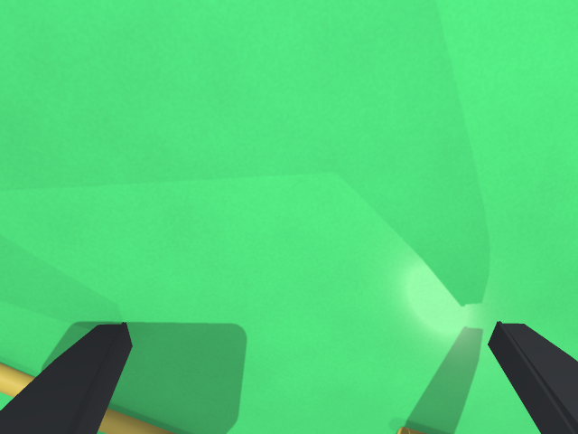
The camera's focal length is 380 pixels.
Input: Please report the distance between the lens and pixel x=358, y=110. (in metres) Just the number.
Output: 0.08
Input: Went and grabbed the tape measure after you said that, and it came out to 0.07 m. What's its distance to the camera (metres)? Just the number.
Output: 0.07
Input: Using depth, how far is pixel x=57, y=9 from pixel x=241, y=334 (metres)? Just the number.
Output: 0.07
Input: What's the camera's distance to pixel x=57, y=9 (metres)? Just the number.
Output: 0.06
